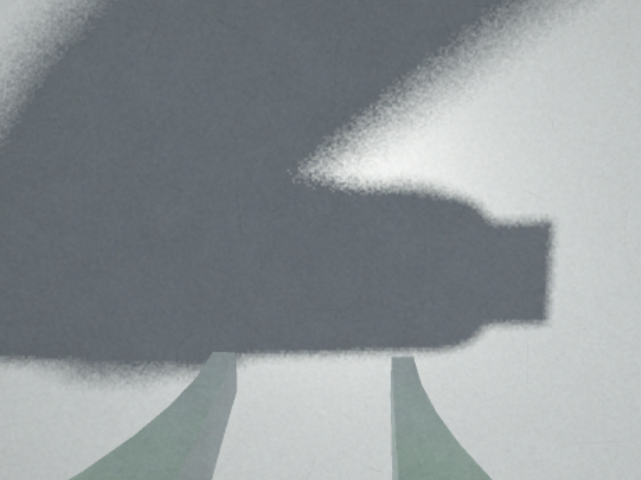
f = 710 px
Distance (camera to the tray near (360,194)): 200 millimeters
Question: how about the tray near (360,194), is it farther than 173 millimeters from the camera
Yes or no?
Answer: Yes

